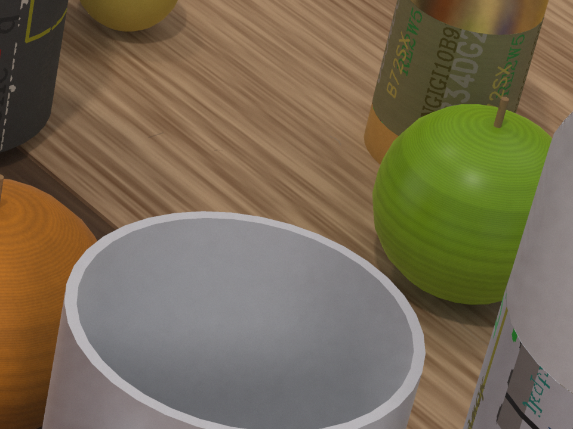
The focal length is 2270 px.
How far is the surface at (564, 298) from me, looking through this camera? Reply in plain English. 457 millimetres.
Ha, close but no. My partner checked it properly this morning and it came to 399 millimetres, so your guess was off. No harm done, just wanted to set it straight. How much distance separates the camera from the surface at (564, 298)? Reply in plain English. No need to estimate: it's 399 millimetres.
